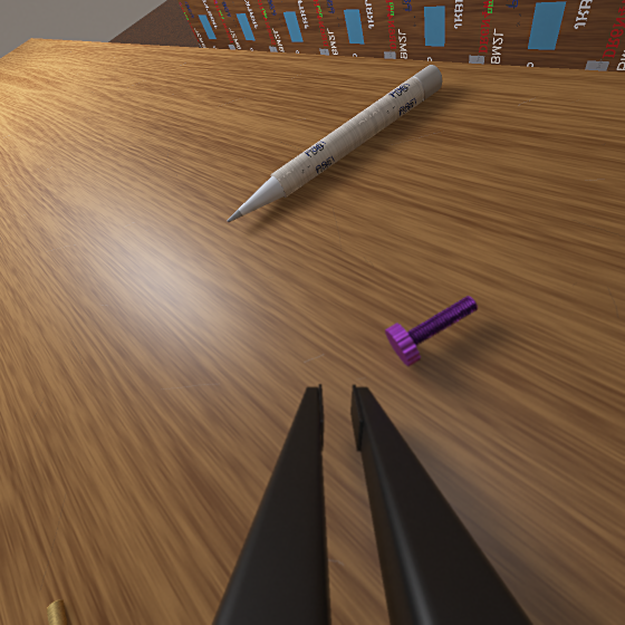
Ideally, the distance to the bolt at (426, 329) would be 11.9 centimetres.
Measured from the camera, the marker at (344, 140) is 18.1 centimetres away.
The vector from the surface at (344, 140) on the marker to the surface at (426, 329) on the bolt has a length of 11.9 centimetres.
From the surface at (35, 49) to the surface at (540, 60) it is 83.7 centimetres.
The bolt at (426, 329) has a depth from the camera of 11.4 centimetres.
